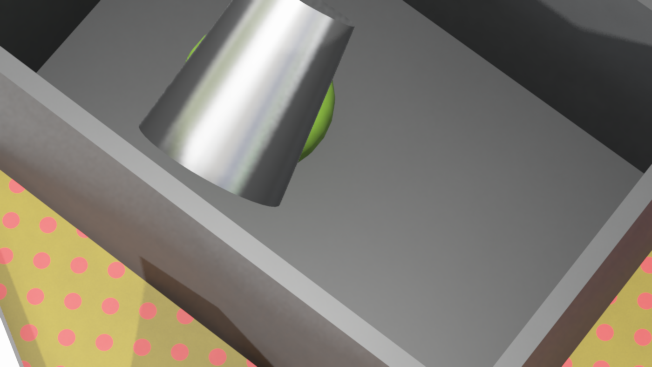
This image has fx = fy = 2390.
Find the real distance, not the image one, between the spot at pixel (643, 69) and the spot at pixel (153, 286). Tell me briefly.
About 26 cm, straight-line.
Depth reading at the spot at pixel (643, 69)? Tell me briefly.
It's about 106 cm away.
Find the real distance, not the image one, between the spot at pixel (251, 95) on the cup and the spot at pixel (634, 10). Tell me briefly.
roughly 17 cm
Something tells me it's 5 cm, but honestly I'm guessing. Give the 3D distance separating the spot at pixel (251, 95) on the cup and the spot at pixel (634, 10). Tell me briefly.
It comes to 17 cm.
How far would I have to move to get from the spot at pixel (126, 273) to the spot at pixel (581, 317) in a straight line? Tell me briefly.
The distance is about 23 cm.
